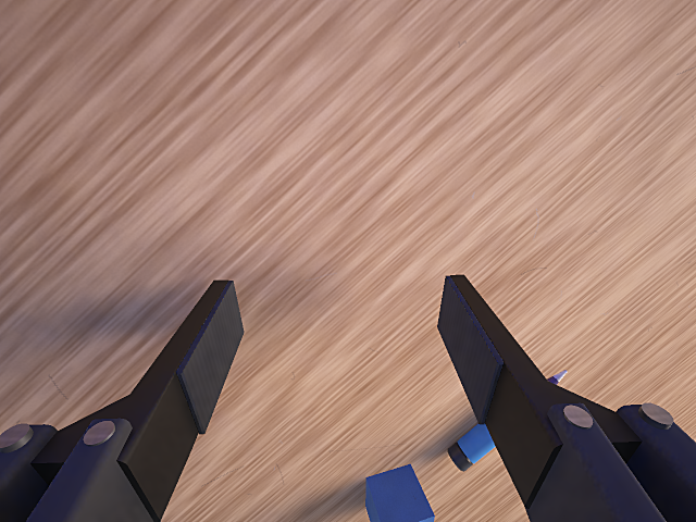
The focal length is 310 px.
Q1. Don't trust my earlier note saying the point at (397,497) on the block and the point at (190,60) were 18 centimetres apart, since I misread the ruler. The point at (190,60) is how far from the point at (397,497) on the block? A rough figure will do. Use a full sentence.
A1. The vector from the point at (397,497) on the block to the point at (190,60) has a length of 22 centimetres.

